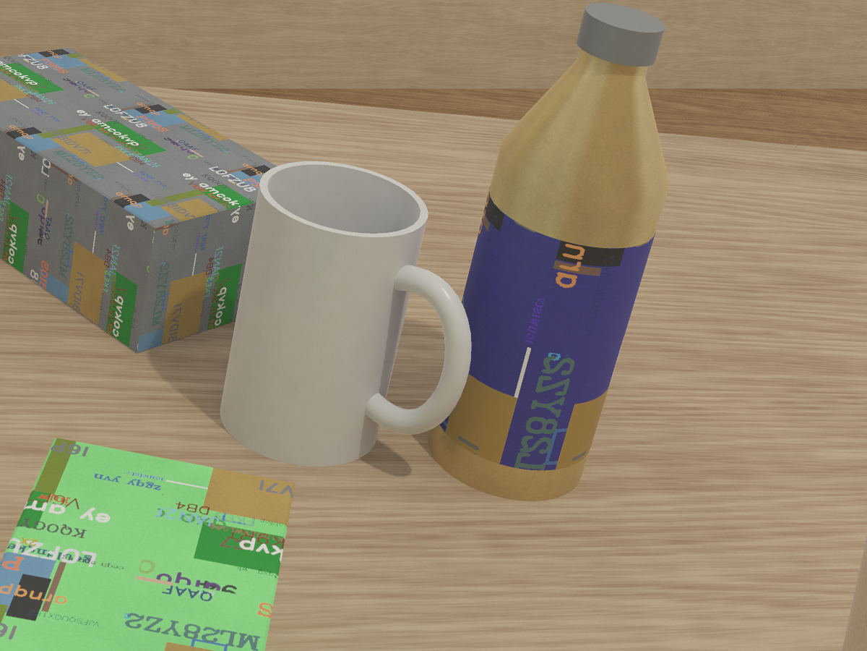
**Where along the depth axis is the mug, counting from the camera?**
Roughly 61.6 cm.

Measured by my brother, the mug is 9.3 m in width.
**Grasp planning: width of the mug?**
That 9.3 m doesn't fit this picture. I'd estimate 9.3 cm.

